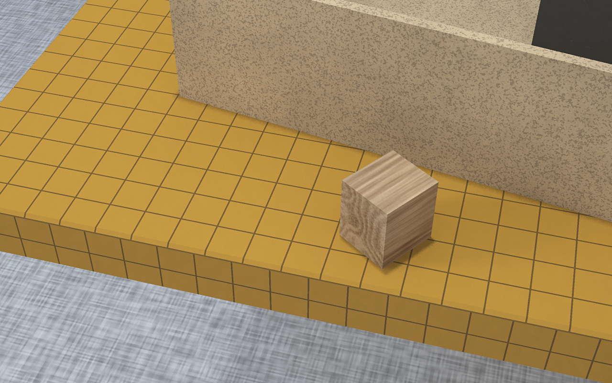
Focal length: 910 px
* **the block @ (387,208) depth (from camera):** 36.3cm
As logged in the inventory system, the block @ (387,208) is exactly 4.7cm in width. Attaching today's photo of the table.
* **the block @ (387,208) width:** 4.7cm
